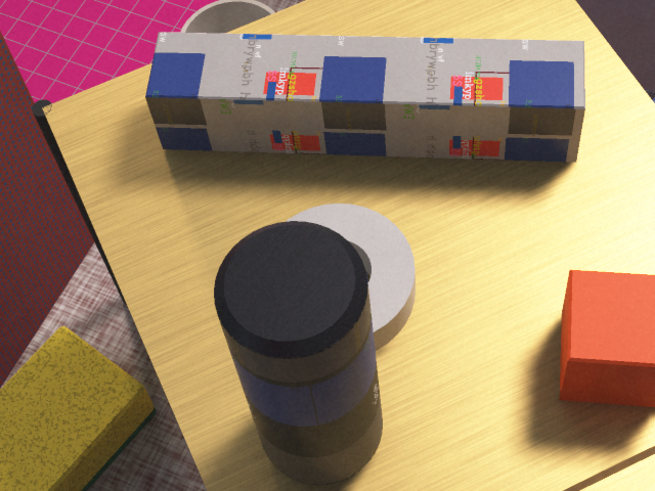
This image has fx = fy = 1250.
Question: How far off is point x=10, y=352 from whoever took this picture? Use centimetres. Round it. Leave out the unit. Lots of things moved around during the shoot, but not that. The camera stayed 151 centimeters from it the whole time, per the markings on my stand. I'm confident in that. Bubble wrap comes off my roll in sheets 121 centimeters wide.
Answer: 151

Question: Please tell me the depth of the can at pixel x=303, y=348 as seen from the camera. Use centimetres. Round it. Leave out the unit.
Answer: 41

